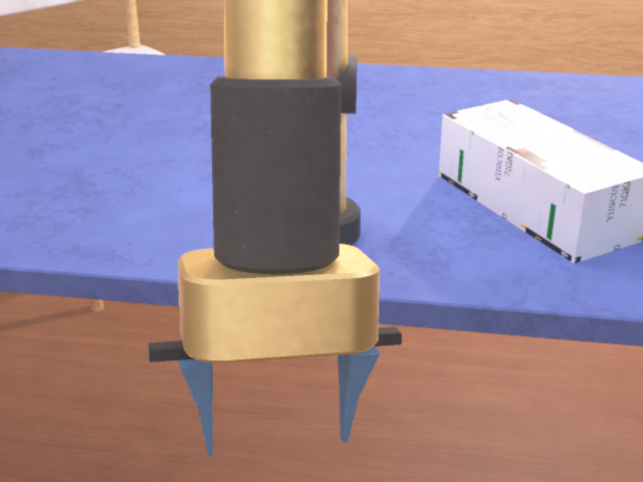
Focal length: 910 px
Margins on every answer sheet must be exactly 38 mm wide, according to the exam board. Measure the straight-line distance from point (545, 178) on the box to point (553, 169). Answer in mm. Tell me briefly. Straight line: 12 mm.
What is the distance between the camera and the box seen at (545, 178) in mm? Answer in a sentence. It's about 912 mm away.
